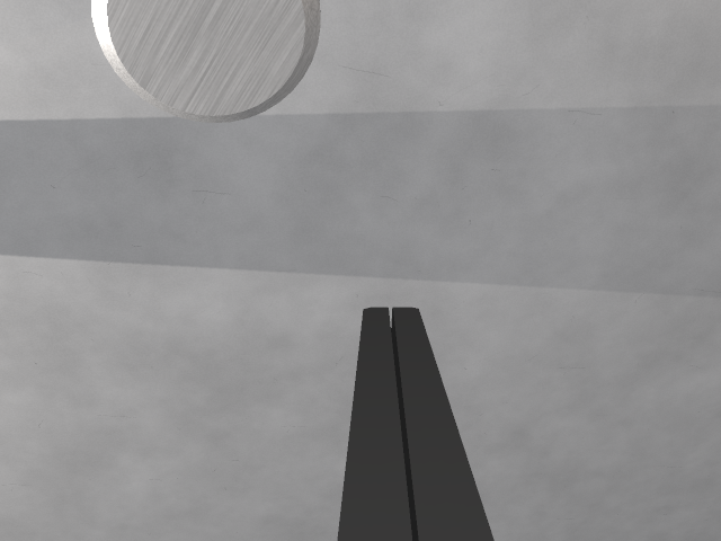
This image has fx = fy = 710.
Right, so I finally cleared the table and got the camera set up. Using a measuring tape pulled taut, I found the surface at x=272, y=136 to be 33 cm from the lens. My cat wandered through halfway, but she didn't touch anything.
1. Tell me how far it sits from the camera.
33 cm.
